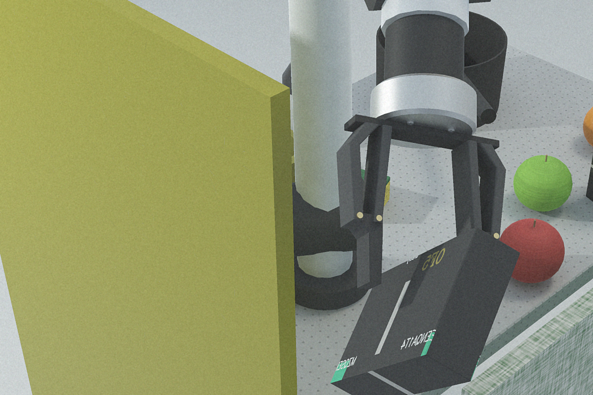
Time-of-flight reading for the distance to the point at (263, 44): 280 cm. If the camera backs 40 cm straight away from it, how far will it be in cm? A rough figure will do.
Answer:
320 cm.
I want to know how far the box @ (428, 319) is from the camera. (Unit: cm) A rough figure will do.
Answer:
~60 cm.
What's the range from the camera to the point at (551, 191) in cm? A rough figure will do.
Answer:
~120 cm.
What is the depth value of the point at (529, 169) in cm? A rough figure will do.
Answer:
~121 cm.
